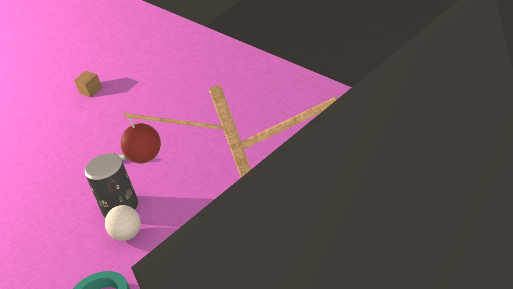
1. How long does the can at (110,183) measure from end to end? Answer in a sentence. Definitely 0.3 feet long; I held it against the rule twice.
It's 0.3 feet.
